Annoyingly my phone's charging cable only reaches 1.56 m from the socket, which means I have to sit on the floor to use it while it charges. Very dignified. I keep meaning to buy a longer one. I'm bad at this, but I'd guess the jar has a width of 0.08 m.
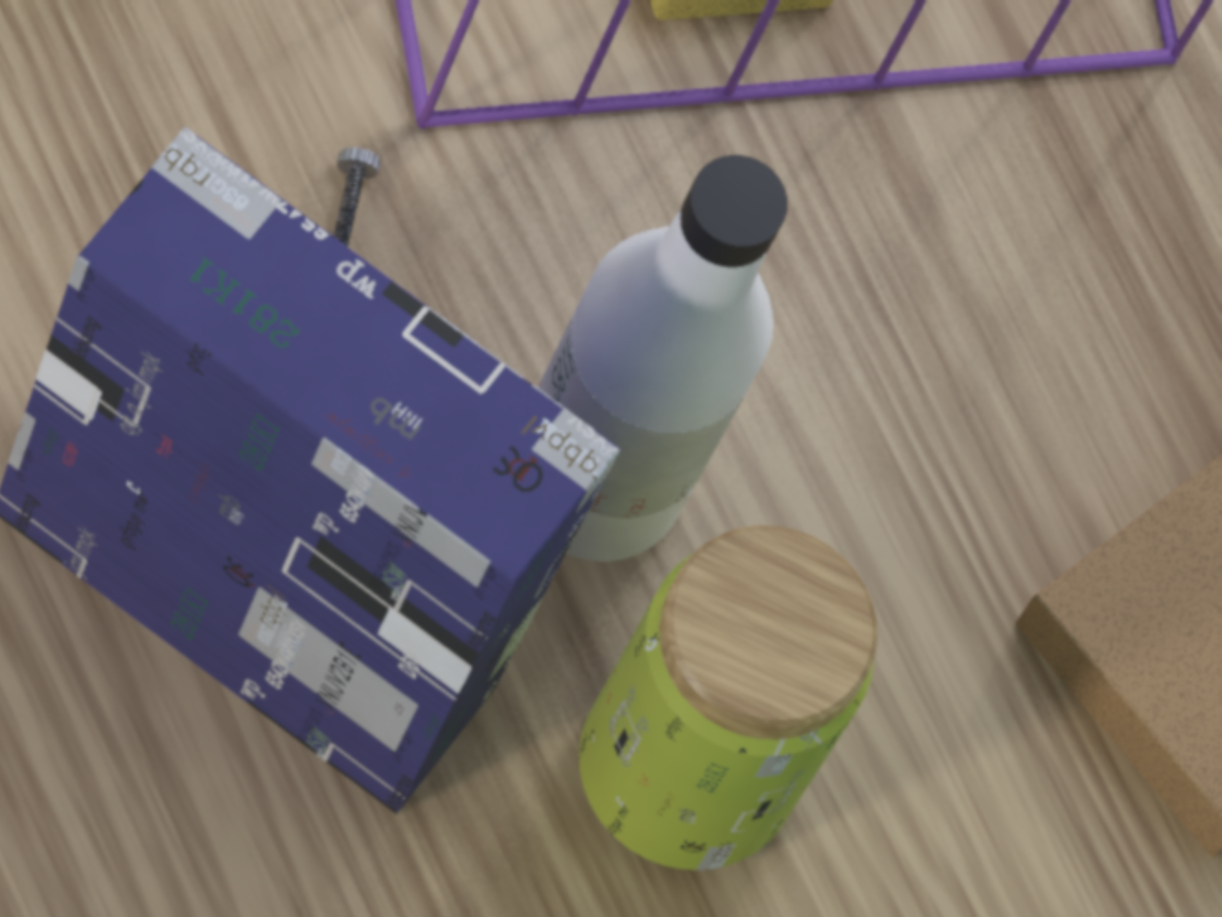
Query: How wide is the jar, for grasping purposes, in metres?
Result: 0.07 m
